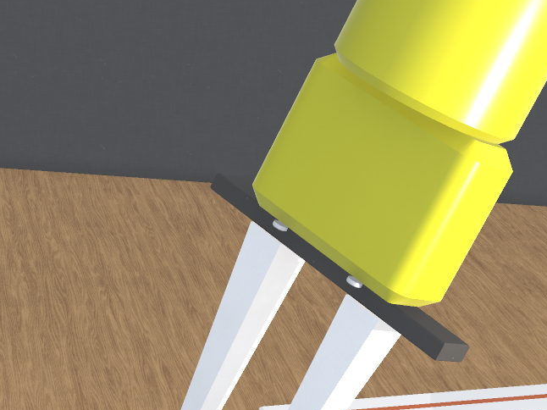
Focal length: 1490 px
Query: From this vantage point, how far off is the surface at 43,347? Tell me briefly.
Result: About 324 cm.
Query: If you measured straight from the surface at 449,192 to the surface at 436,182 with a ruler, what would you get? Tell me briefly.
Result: About 0.5 cm apart.
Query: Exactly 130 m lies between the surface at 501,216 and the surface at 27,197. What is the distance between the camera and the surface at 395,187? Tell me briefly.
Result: Close to 43.4 cm.
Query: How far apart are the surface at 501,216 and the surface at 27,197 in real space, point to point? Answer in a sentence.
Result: It looks closer to 133.2 cm, so I'd double-check that 130 m.
